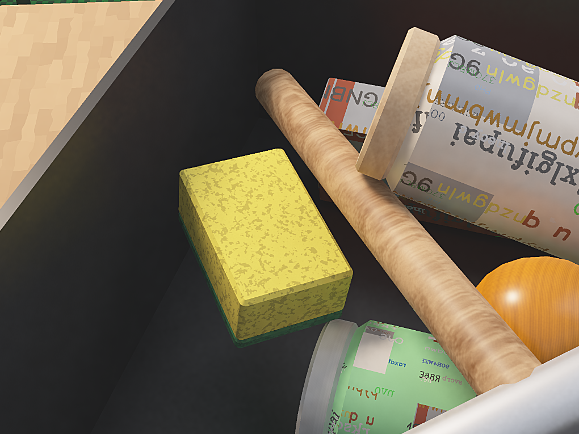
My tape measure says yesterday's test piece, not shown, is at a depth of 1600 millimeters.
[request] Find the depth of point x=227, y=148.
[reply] 589 millimeters.
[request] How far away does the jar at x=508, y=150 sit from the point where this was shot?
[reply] 360 millimeters.
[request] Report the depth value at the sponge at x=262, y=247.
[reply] 403 millimeters.
